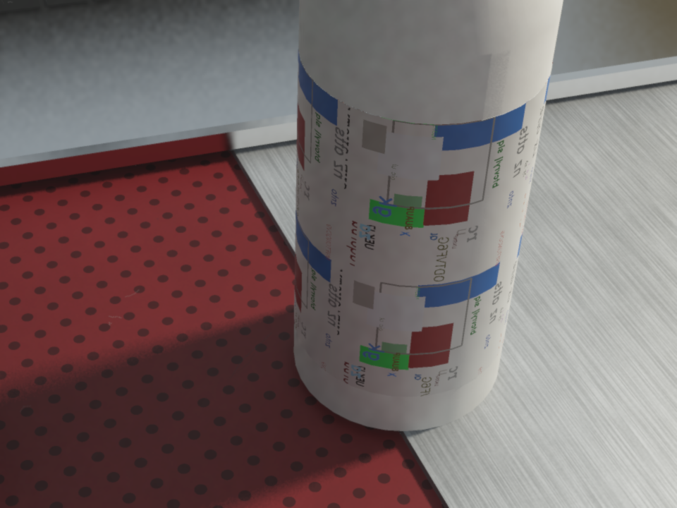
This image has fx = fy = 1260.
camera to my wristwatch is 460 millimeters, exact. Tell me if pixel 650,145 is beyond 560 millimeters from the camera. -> No
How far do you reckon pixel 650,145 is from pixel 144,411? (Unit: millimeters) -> 219 millimeters
